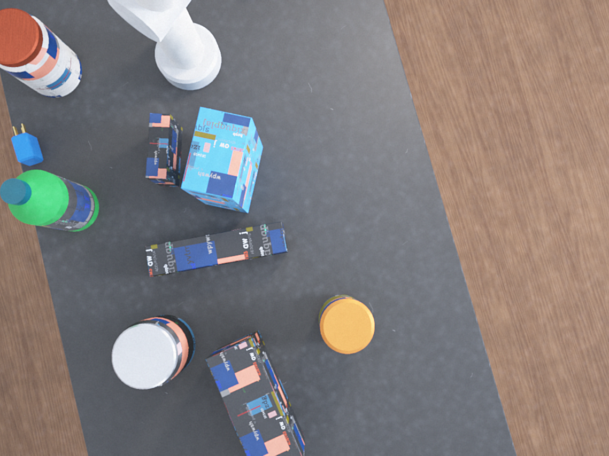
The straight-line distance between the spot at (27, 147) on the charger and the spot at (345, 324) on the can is 510 millimeters.
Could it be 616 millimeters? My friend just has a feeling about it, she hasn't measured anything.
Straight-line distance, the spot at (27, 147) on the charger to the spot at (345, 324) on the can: 510 millimeters.
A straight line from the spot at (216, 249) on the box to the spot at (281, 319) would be 138 millimeters long.
